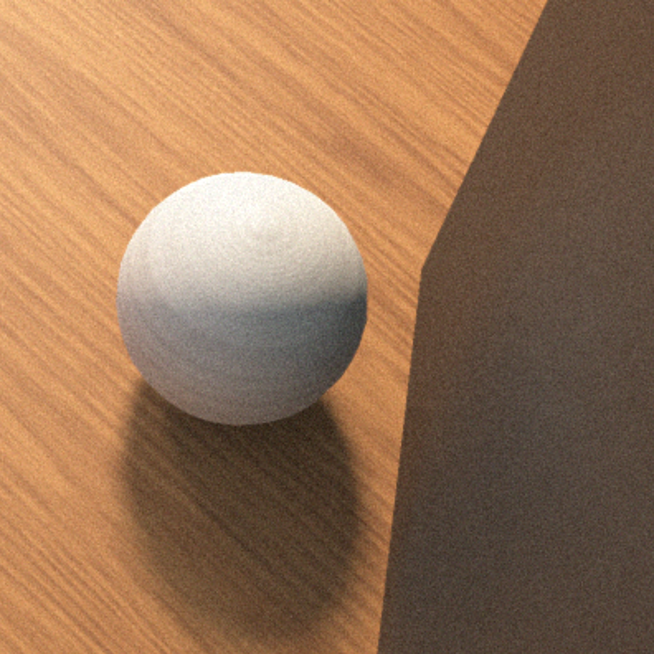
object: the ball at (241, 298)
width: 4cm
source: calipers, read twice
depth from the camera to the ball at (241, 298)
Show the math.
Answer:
Real size ~ 4.0 cm (given)
Opposite edges: (118, 281), (366, 316)
Size in the image = sqrt((366 - 118)**2 + (316 - 281)**2) = 250 px
Focal length ~ 1490 px
Depth = focal length * real size / size in the image = 1490 * 4.0 / 250 = 23.8 cm
